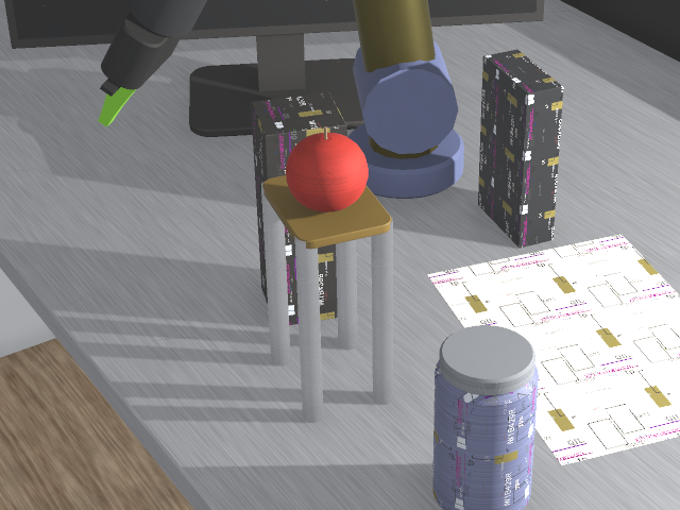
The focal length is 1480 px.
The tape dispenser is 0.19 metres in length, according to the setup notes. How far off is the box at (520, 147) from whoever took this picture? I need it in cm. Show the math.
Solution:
Real size ≈ 18.7 cm
Edges: (517, 244), (523, 54)
Size in pixels = √((523 − 517)² + (244 − 54)²) = 190 px
Distance = focal length × real size / size in pixels = 1480 × 18.7 / 190 = 145.7 cm
